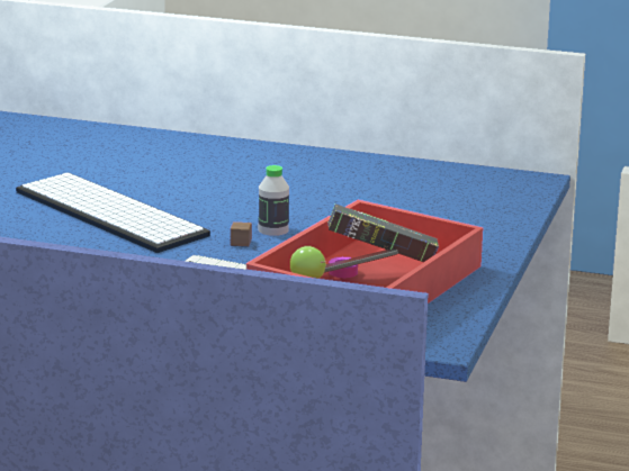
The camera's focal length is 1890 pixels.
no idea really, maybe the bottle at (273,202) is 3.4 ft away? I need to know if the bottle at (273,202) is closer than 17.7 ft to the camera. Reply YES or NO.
YES
